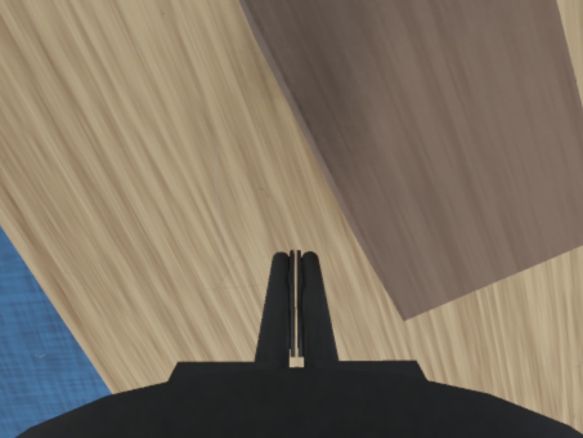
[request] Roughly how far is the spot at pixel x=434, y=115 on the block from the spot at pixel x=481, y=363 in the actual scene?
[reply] Approximately 16 centimetres
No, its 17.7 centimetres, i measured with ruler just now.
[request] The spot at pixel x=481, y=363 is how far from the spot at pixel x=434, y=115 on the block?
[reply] 17.7 centimetres
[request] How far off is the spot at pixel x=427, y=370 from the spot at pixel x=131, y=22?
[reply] Approximately 24.2 centimetres
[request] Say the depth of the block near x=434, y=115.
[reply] Approximately 6.3 centimetres
